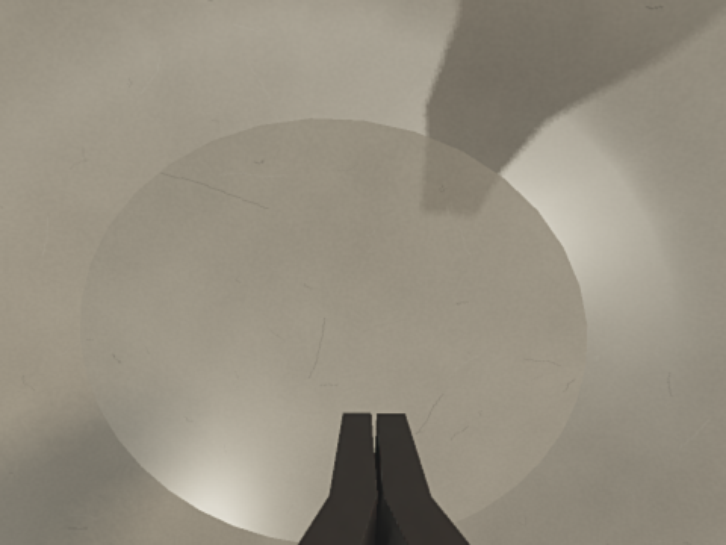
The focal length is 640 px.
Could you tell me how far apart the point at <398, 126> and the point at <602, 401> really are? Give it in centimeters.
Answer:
7.5cm
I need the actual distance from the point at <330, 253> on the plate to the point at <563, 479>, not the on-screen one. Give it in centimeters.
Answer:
7.7cm
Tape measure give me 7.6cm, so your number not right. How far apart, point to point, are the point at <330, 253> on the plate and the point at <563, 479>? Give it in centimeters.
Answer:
7.6cm
